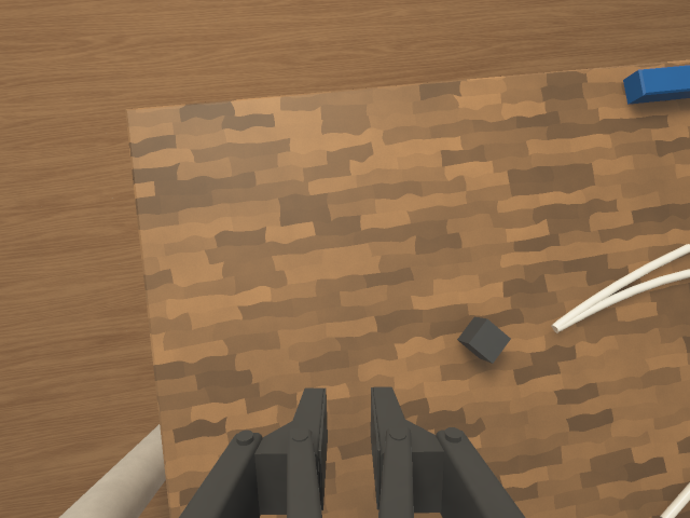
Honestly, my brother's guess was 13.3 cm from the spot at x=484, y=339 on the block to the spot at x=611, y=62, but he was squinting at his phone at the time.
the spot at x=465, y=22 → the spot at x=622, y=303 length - 111.3 cm
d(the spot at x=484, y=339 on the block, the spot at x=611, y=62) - 131.3 cm
